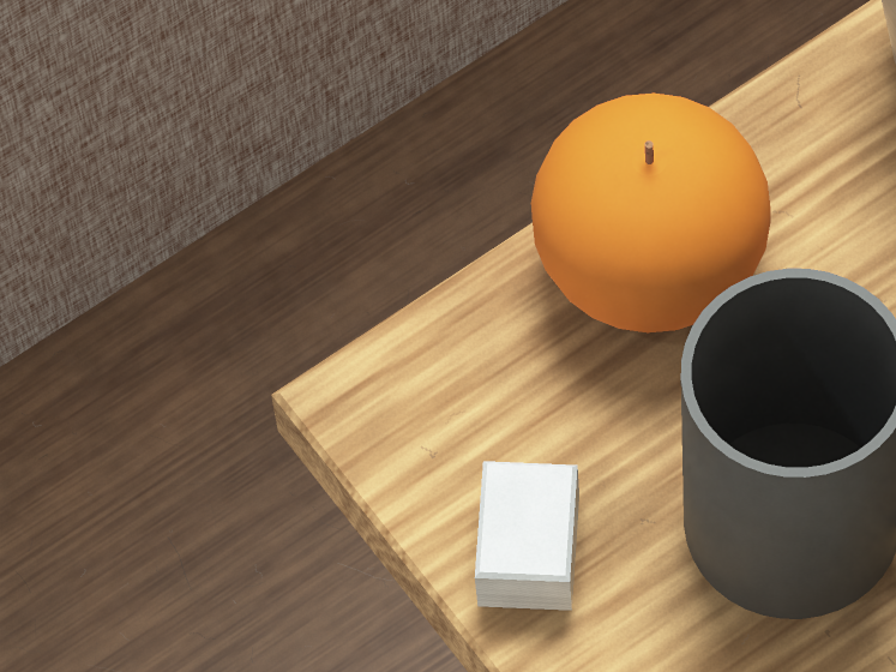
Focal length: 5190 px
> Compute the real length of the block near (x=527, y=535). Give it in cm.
About 4cm.
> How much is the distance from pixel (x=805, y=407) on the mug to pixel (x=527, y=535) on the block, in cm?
About 9cm.
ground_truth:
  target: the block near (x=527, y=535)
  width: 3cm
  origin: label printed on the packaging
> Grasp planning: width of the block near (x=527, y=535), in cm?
3cm.
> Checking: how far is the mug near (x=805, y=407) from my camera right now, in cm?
About 163cm.
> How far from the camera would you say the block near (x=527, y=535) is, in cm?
About 160cm.
